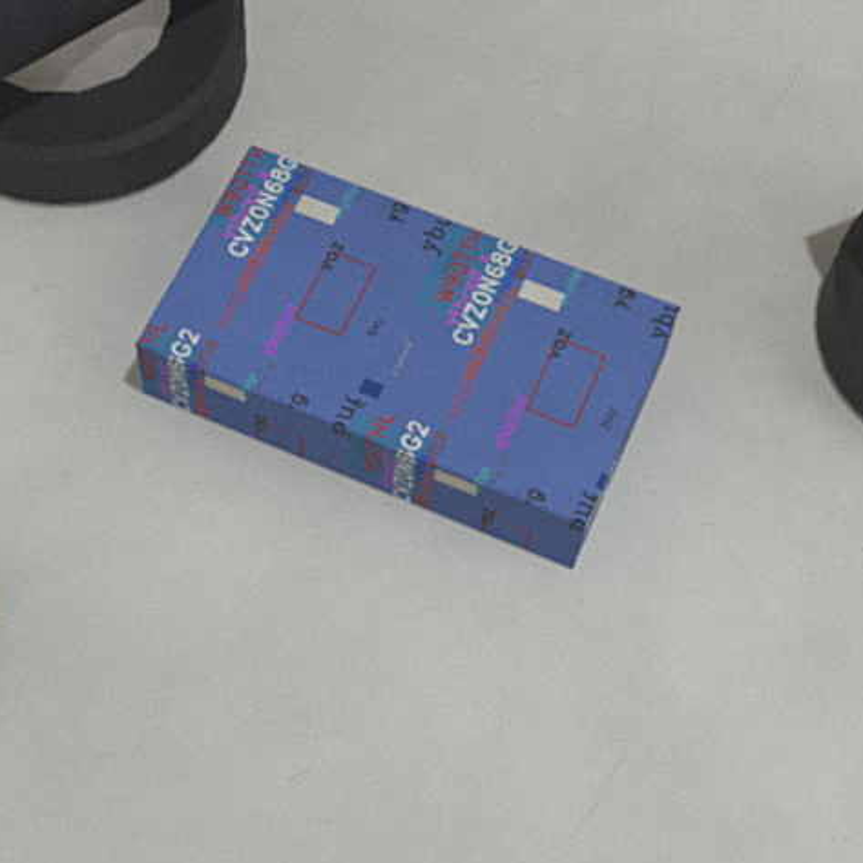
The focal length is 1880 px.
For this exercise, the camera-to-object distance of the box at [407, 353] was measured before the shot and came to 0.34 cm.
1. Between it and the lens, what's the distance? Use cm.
About 64.8 cm, going by the photo. Is 0.34 cm a typo?
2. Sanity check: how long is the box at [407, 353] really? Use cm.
16.8 cm
